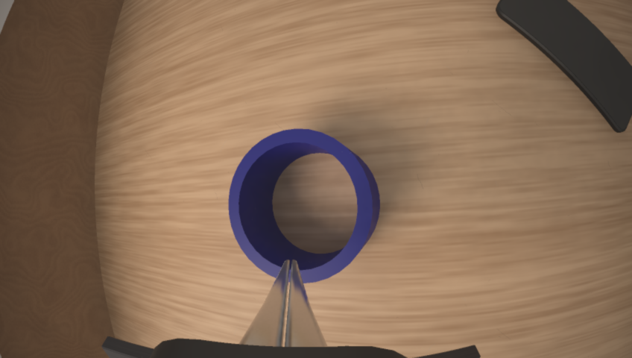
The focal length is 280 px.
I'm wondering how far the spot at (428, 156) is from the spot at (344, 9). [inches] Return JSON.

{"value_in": 5.6}

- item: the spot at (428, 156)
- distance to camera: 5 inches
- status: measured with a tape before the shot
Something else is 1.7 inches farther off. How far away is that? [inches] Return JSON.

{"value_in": 6.7}

